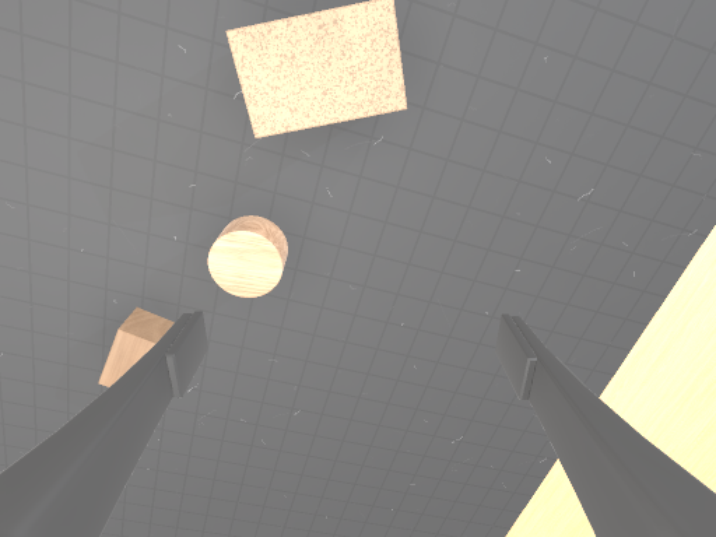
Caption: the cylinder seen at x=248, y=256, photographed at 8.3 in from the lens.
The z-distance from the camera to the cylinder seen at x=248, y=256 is 8.3 in.
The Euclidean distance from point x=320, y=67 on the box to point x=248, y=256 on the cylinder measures 3.8 in.
